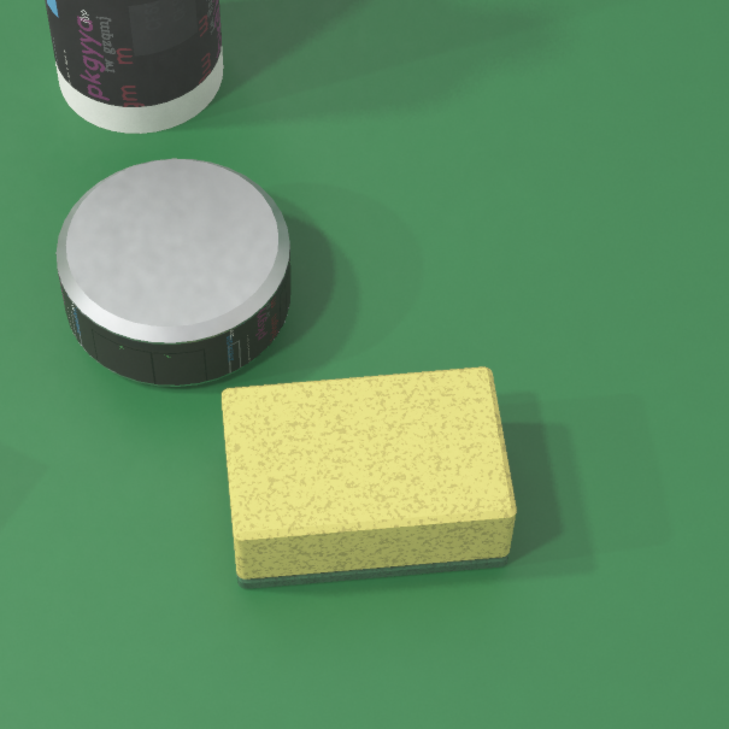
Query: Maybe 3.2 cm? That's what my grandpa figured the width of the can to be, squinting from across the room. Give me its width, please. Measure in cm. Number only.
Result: 8.3
